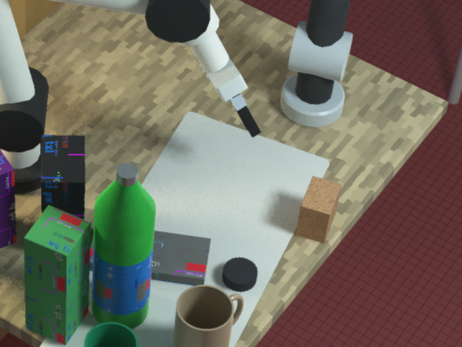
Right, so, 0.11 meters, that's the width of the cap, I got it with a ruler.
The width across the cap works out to 0.11 meters.
